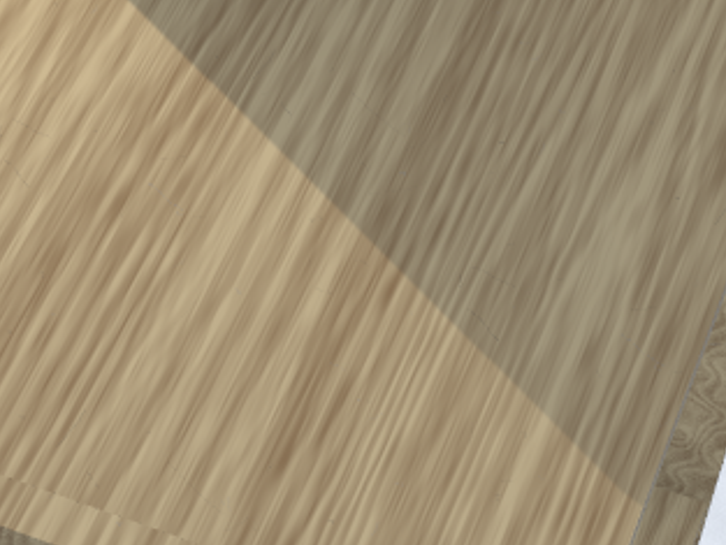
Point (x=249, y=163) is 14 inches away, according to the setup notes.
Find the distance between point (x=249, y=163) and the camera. 14 inches
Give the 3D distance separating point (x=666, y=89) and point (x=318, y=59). ~1.8 inches
